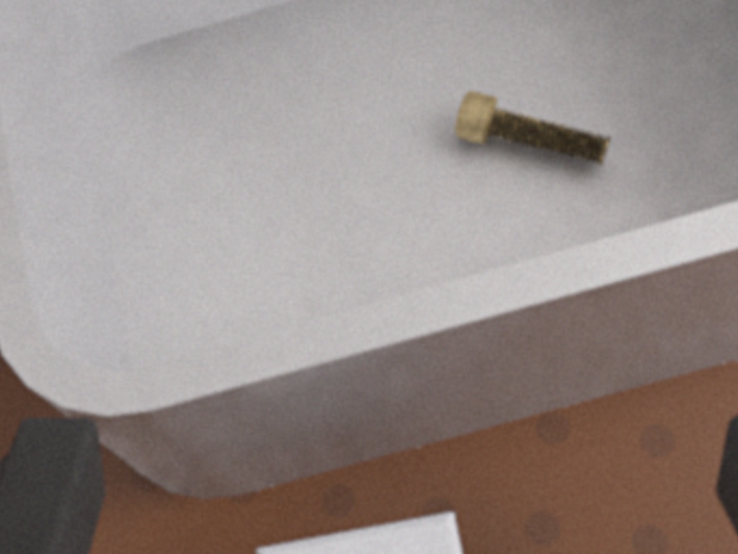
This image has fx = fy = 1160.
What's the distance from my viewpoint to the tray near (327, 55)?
Close to 20 centimeters.
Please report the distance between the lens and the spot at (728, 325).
About 15.8 centimeters from the camera.
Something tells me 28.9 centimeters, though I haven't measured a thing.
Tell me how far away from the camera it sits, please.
Its depth is about 15.8 centimeters.
